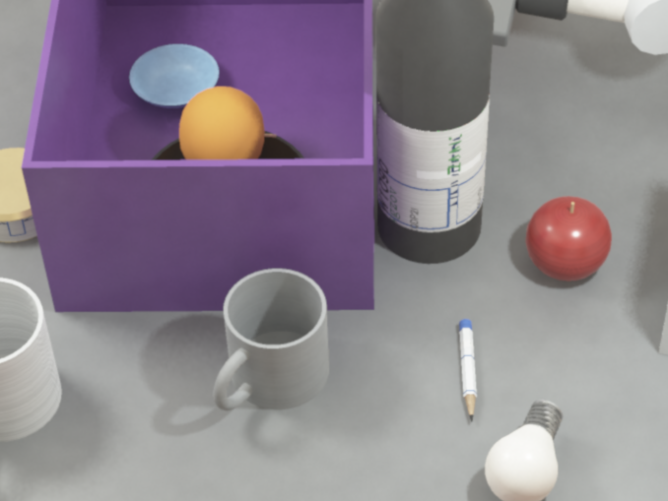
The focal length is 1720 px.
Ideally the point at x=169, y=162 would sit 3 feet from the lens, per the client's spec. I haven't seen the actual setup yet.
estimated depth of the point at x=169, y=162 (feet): 4
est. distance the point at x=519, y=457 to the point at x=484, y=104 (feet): 1
